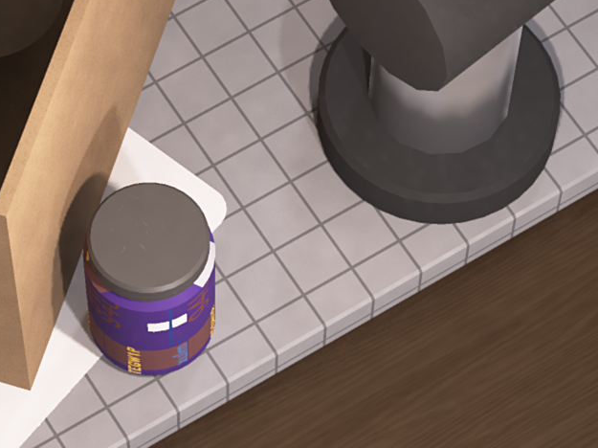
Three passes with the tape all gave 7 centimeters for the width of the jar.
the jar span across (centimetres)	7
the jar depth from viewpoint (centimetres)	162
